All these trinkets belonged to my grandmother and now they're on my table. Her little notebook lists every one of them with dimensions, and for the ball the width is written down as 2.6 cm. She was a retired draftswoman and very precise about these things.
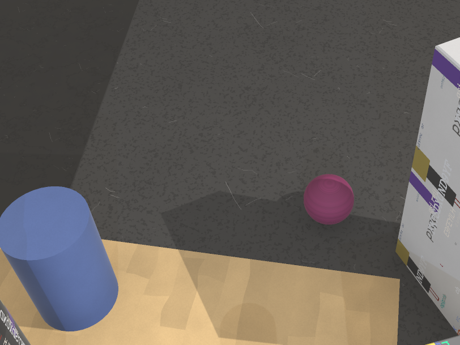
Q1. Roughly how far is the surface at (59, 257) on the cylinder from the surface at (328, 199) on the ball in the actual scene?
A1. I get 13.4 cm.

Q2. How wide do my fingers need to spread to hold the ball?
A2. Based on your figure, 2.6 cm.

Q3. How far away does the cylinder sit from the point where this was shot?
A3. Depth: 26.3 cm.

